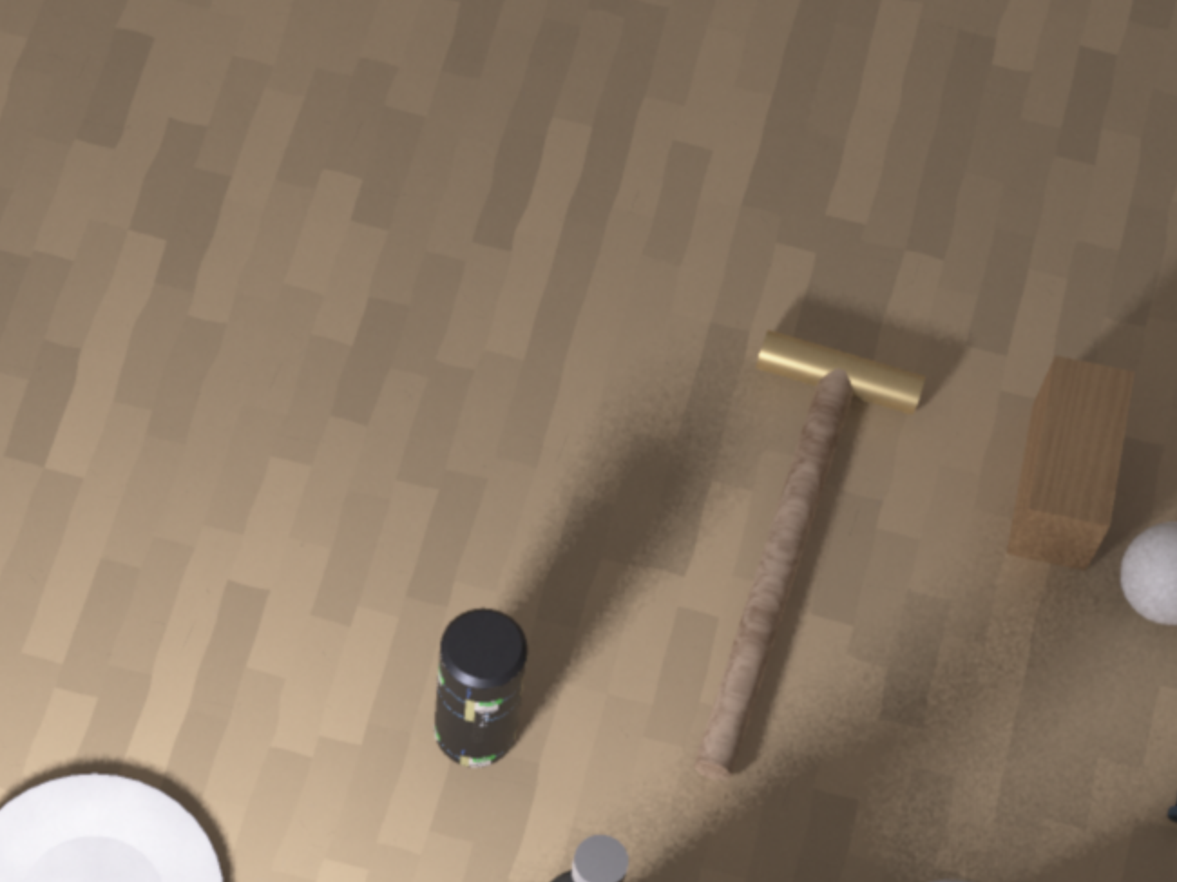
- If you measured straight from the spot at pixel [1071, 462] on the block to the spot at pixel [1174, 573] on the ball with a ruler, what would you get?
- 0.1 m.
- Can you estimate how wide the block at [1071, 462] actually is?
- 0.06 m.
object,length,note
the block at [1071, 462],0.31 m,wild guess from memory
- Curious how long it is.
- 0.13 m.
